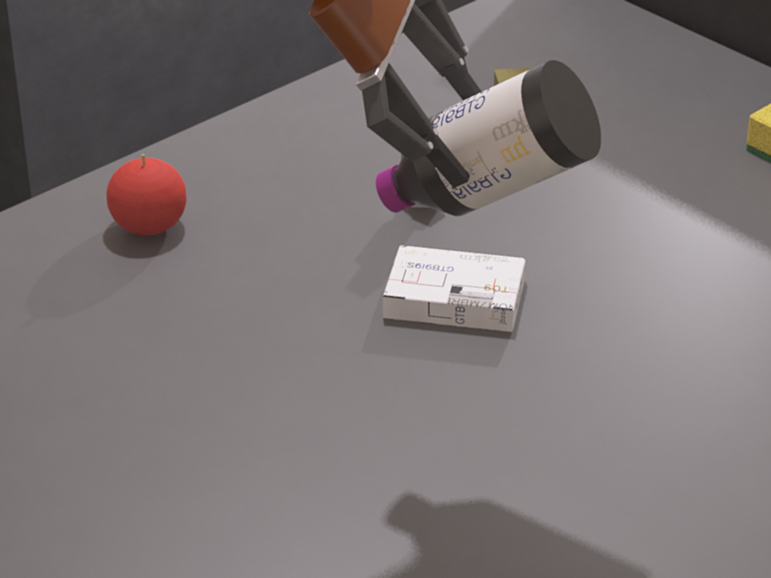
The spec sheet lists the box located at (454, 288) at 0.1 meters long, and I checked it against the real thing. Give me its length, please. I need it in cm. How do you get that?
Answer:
Actual span = 10.0 cm (as stated)
Answer: 10.0 cm
